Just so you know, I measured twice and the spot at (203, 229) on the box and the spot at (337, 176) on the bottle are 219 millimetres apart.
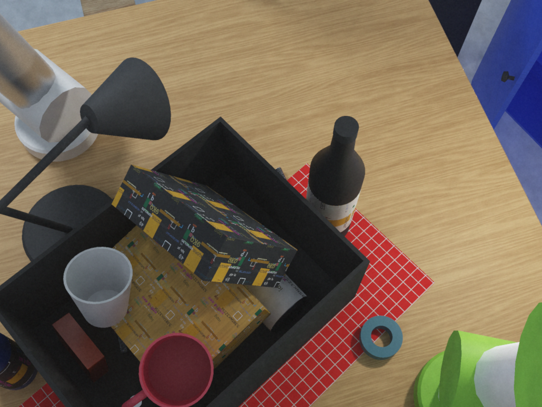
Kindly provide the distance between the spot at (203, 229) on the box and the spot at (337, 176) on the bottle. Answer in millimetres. 219 millimetres.
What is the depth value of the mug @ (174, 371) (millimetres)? 953 millimetres.
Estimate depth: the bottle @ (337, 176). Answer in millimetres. 952 millimetres.
